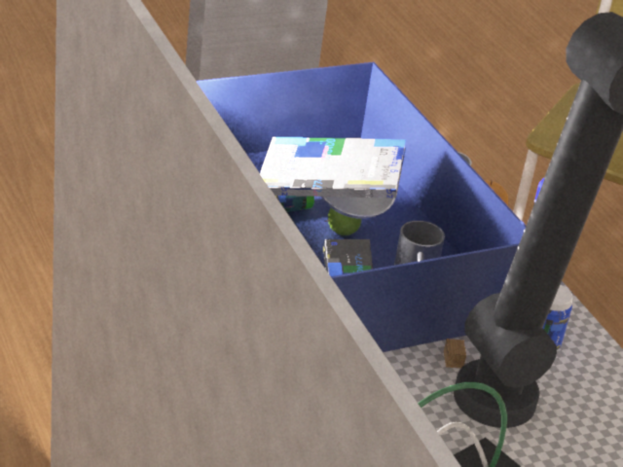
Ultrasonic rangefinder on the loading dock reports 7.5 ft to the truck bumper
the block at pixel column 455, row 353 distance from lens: 7 ft
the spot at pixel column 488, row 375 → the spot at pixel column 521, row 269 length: 0.6 ft
